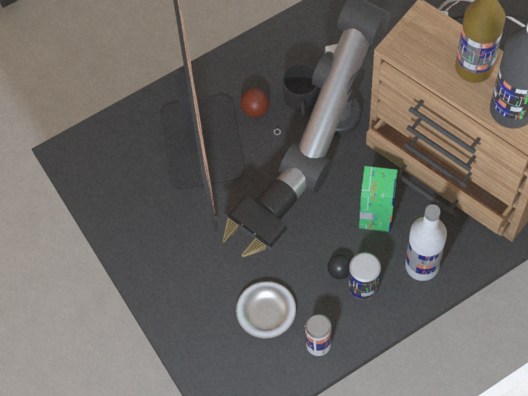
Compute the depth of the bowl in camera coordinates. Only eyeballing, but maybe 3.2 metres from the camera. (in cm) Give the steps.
Real span ≈ 12.6 cm
Endpoints: (236, 310), (295, 310)
Span in pixels = 295 − 236 = 59 px
Focal length ≈ 1220 px
Depth = focal length × real span ÷ span in pixels = 1220 × 12.6 ÷ 59 = 260.5 cm
